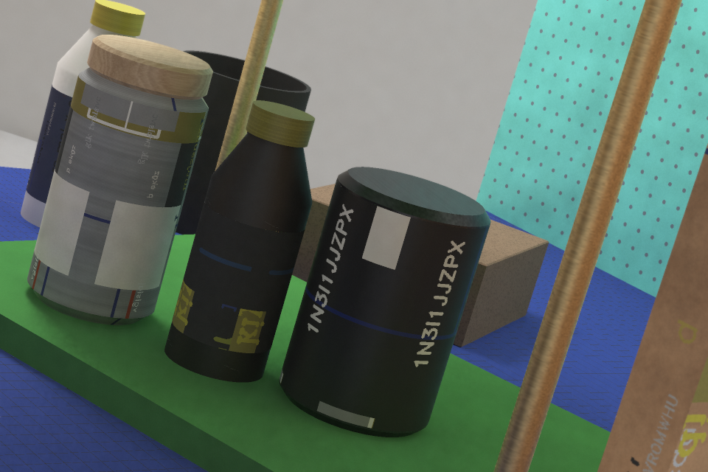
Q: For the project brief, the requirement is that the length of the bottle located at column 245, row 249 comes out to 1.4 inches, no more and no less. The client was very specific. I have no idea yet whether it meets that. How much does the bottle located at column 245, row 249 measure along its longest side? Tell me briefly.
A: 5.2 inches end to end.
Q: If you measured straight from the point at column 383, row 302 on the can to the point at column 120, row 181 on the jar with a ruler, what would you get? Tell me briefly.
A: Around 5.6 inches.
